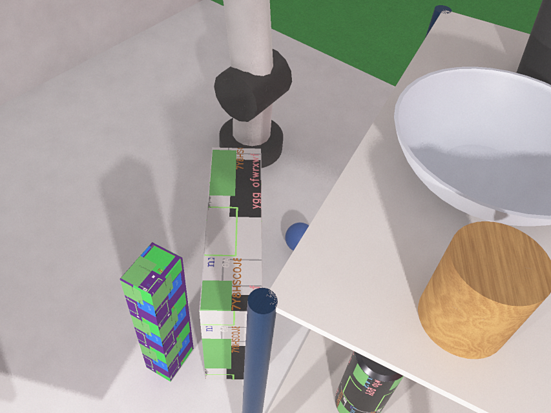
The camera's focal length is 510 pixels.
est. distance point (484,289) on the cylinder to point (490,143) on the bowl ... 200 mm
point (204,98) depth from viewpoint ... 957 mm
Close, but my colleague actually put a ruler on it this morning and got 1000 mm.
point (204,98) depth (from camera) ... 1000 mm
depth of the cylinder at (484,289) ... 274 mm
